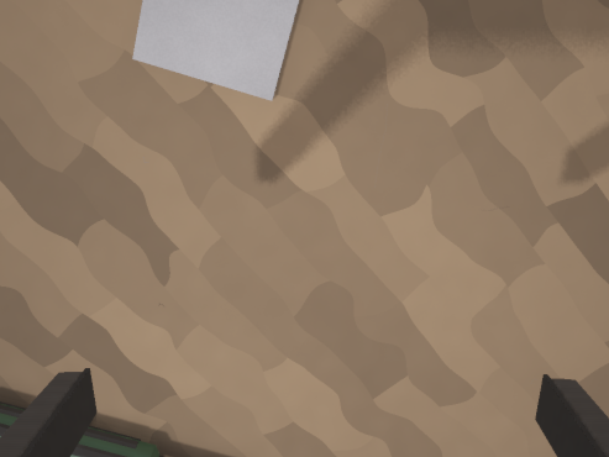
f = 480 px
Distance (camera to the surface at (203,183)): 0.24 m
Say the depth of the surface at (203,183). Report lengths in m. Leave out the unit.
0.24
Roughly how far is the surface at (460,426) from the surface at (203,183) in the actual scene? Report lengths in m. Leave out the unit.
0.205
